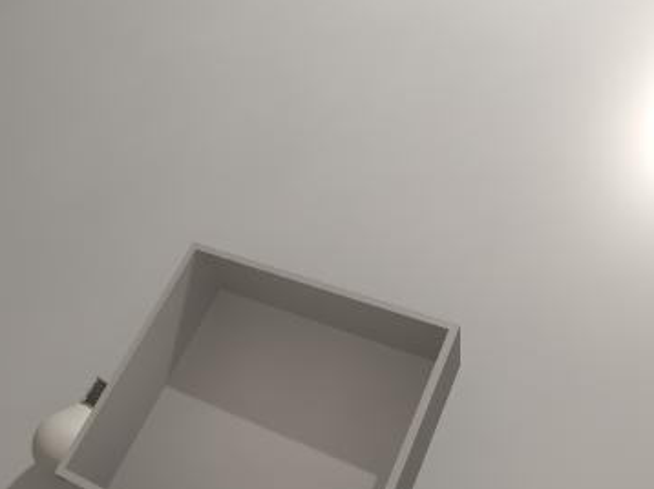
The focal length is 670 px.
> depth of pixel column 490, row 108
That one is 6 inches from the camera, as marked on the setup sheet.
6 inches
